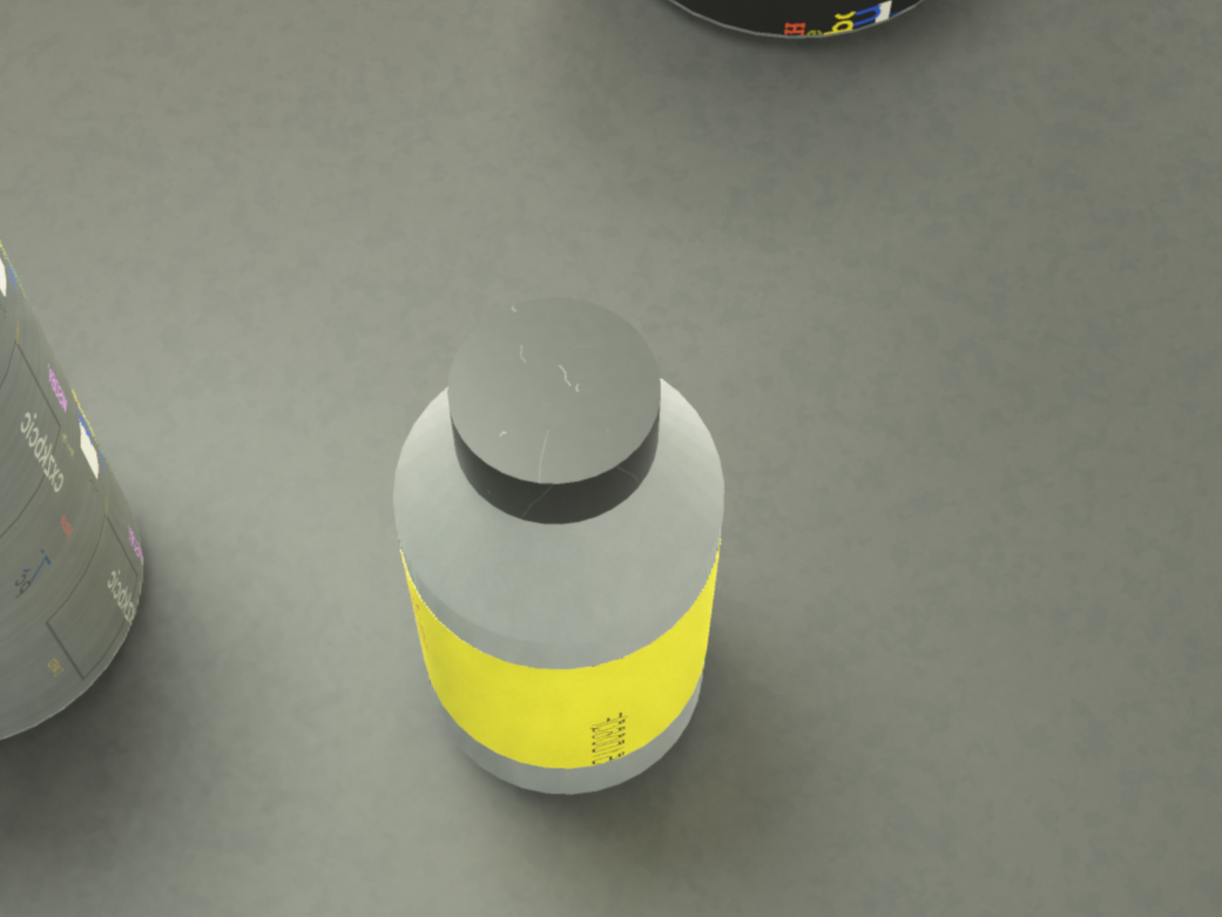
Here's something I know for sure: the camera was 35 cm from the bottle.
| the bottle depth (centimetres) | 35 |
